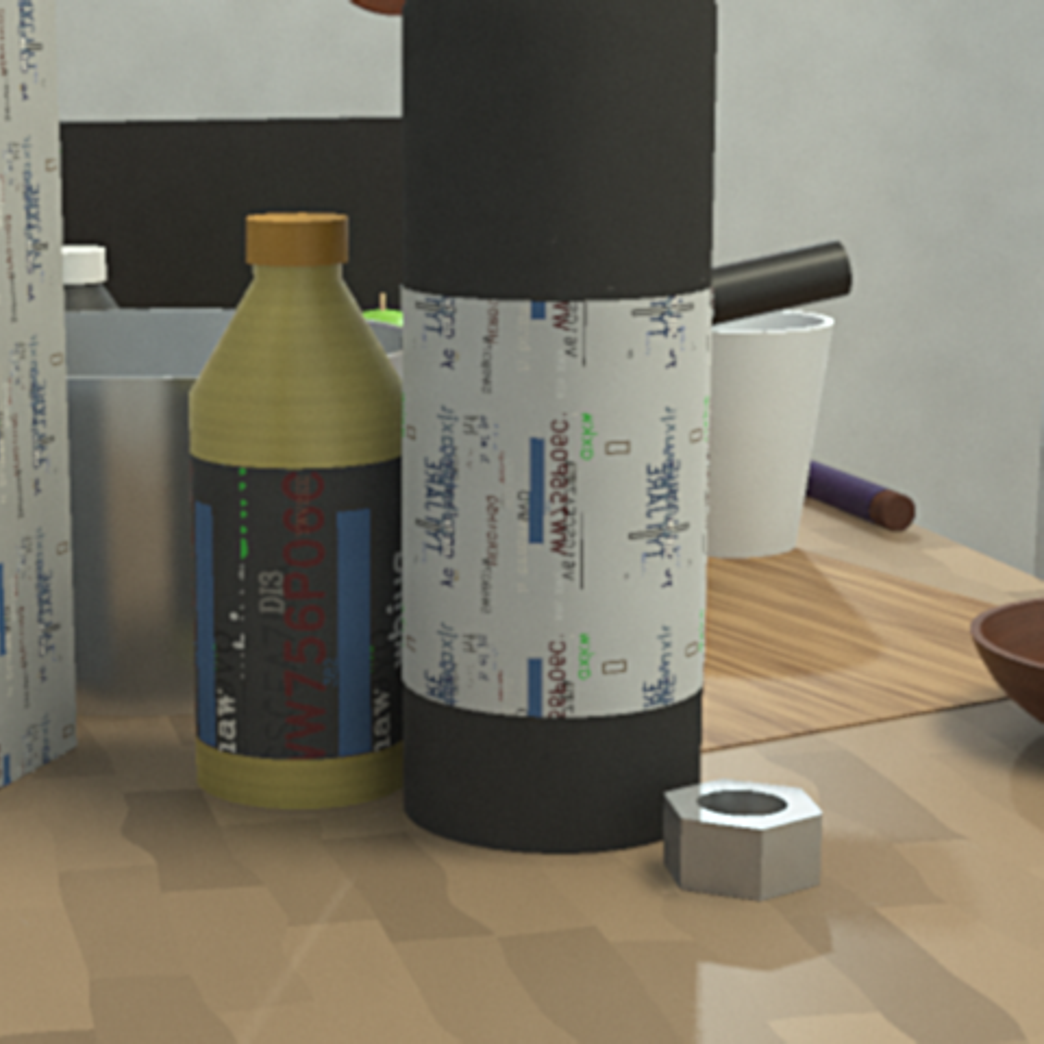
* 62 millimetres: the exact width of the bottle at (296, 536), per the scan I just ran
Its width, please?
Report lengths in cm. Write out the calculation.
True size = 6.2 cm (as stated)
No estimate is needed, so the answer is 6.2 cm.
